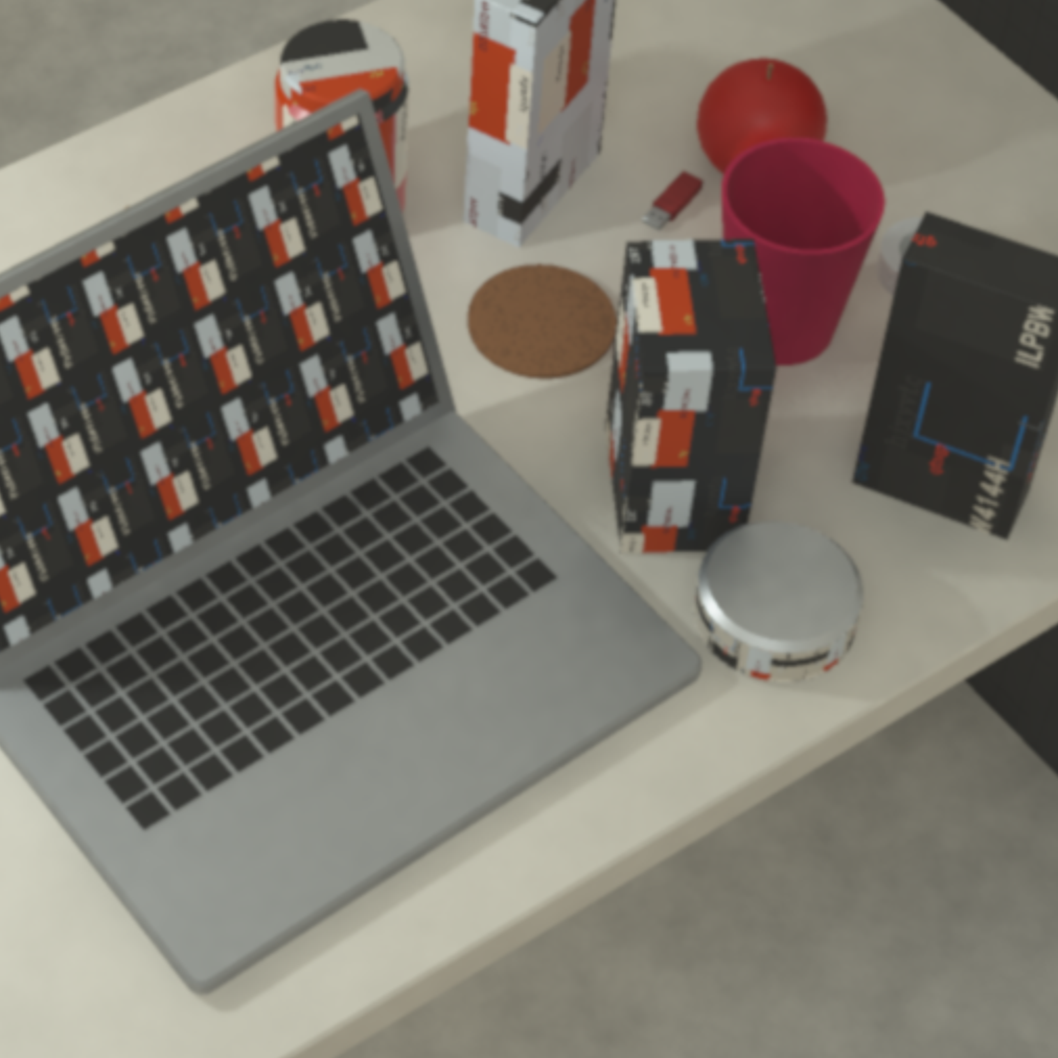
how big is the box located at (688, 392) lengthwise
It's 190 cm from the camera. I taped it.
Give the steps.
Distance: about 190.0 cm (from the question)
Edge pixels: (673, 550), (709, 238)
Size in pixels = sqrt((709 - 673)^2 + (550 - 238)^2) = 314 px
Focal length: about 2860 px
Physical size = distance * size in pixels / focal length = 190.0 * 314 / 2860 = 20.9 cm
